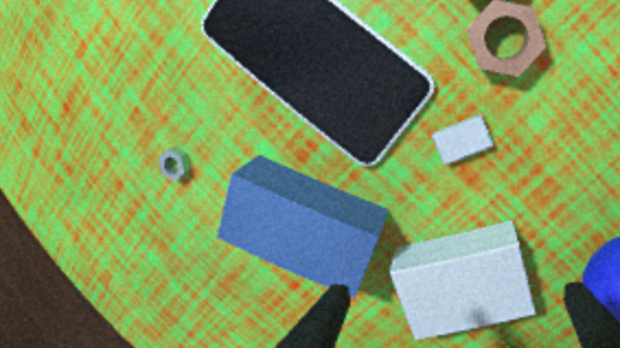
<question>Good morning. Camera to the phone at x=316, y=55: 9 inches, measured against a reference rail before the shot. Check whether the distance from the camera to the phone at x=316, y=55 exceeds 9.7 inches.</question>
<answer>No</answer>
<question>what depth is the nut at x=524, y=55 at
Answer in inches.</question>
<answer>7.5 inches</answer>
